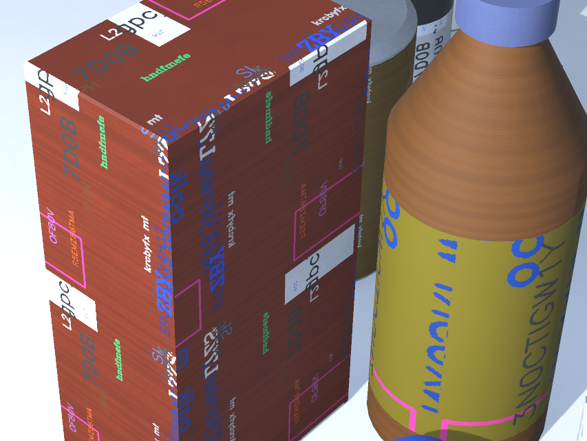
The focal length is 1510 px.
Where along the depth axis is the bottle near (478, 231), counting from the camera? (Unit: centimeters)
45.7
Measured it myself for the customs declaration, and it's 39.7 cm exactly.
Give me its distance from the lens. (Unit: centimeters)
39.7
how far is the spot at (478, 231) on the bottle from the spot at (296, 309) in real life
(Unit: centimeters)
6
